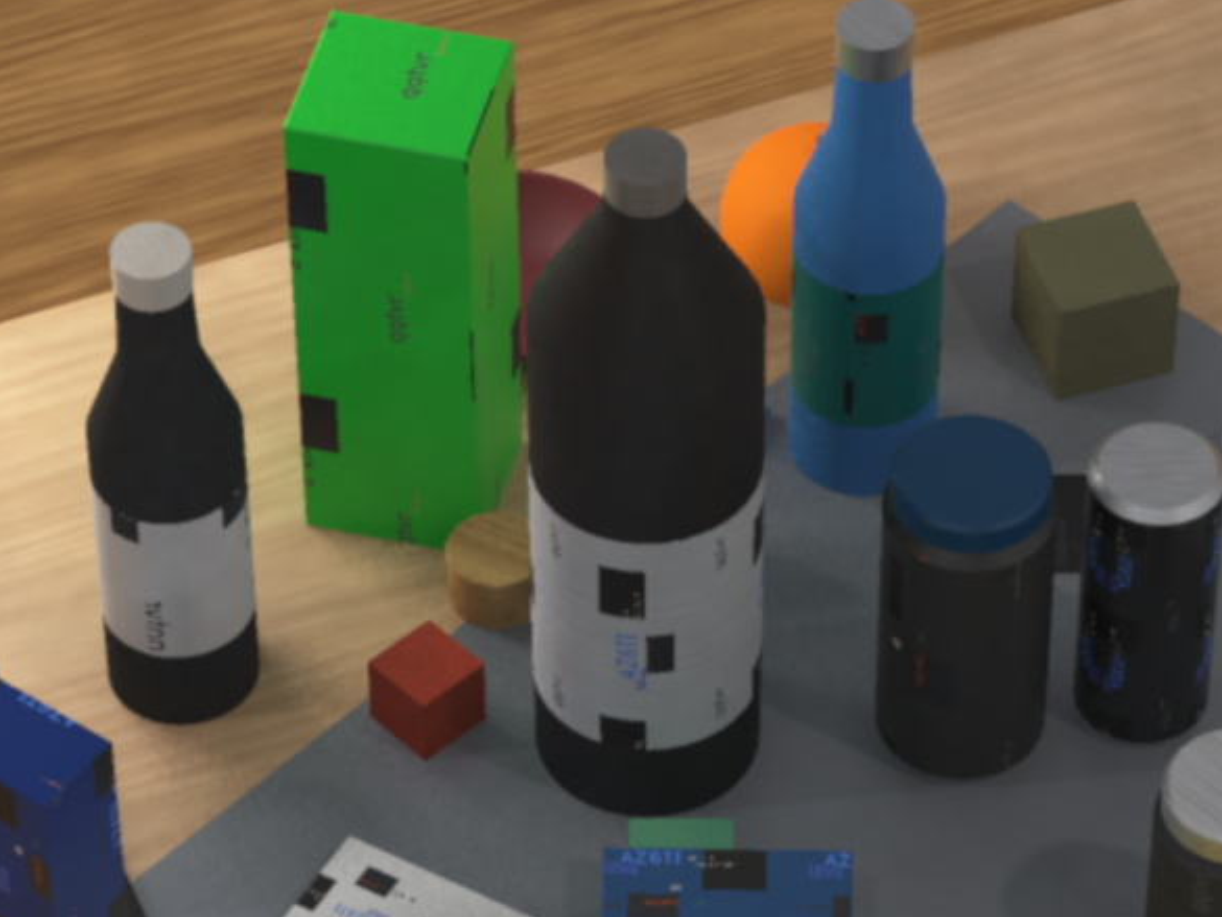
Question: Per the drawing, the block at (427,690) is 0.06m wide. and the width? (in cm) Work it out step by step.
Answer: True size = 6.0 cm, as given
There's nothing to calculate: the width is 6.0 cm.
